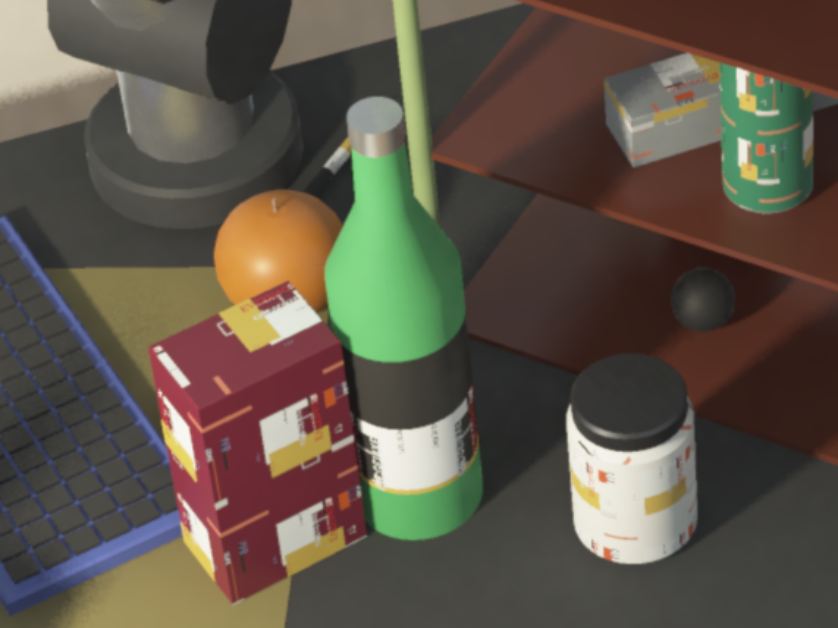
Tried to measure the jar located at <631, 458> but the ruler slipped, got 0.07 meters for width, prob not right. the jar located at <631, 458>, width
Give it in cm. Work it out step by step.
Distance ≈ 193.5 cm
Endpoints: (570, 460), (694, 456)
Span in pixels = √((694 − 570)² + (460 − 456)²) = 124 px
Focal length ≈ 3400 px
Real span = distance × span in pixels / focal length = 193.5 × 124 / 3400 = 7.1 cm
